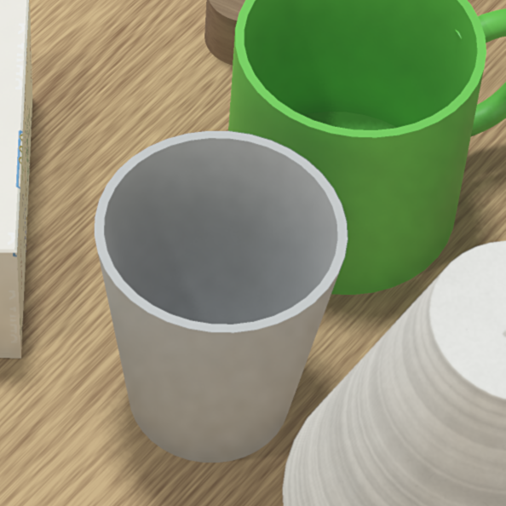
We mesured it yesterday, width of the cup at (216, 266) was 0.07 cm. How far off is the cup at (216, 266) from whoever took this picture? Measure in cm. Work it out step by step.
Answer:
0.07 cm can't be right, so I'll go by the picture.
Physical size: about 7.5 cm
Edge pixels: (112, 317), (339, 269)
Apparent size = sqrt((339 - 112)^2 + (317 - 269)^2) = 232 px
Focal length: about 2390 px
Distance from the camera = focal length * physical size / apparent size = 2390 * 7.5 / 232 = 77.3 cm
